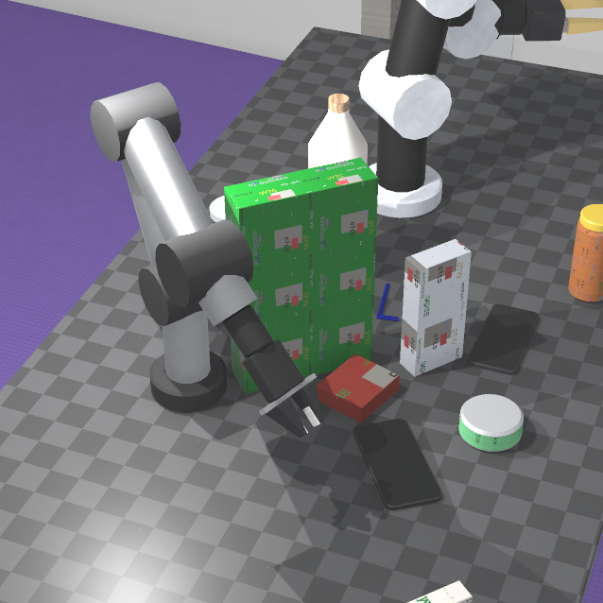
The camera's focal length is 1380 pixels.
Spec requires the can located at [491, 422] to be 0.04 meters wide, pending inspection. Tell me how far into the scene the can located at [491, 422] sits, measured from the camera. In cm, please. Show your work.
True size ≈ 8.4 cm
Edge pixels: (459, 418), (522, 426)
Size in pixels = √((522 - 459)² + (426 - 418)²) = 64 px
Depth = focal length × true size / size in pixels = 1380 × 8.4 / 64 = 181.1 cm
